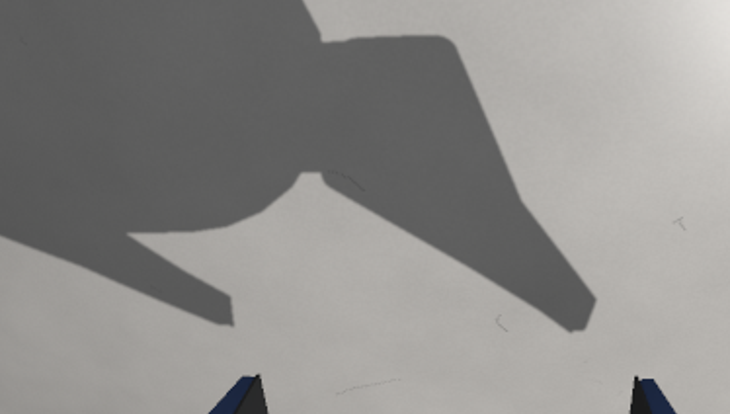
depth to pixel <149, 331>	16.2 cm
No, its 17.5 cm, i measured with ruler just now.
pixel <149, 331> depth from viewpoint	17.5 cm
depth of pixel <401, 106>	12 cm
